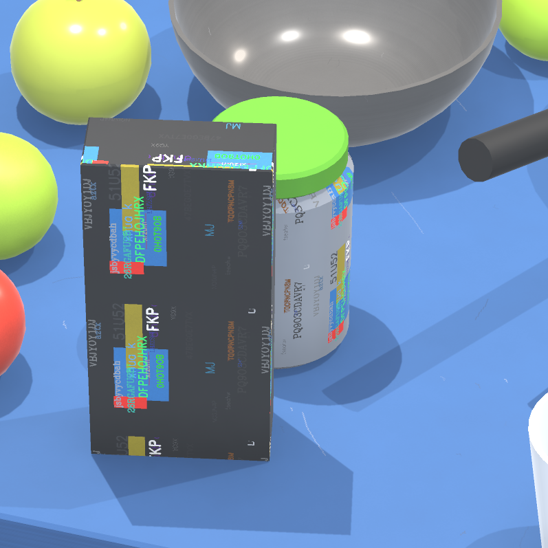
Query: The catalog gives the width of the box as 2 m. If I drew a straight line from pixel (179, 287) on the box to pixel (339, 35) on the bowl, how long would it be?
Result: Estimated: 0.38 m.
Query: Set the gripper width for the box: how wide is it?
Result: I think there's been a mix-up: it looks like 0.09 m, not 2 m.
